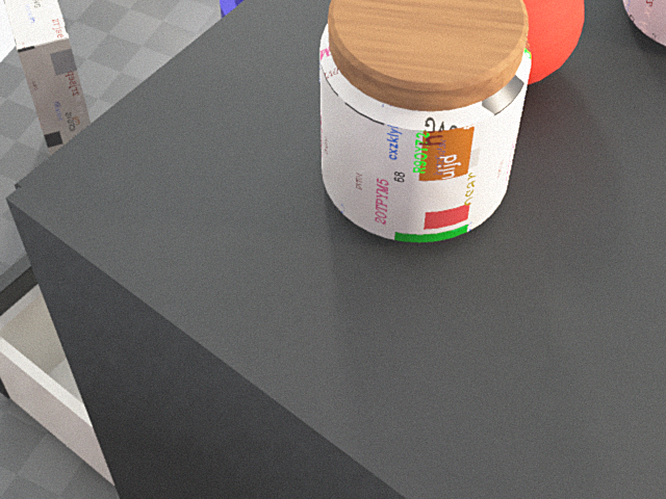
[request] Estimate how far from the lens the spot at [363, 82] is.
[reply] 433 millimetres
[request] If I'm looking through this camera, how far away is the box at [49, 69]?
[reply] 869 millimetres
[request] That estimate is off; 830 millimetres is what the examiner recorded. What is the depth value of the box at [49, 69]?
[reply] 830 millimetres
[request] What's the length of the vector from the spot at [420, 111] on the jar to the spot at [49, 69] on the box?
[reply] 482 millimetres
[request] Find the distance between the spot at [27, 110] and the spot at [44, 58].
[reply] 206 millimetres
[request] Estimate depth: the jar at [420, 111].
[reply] 416 millimetres
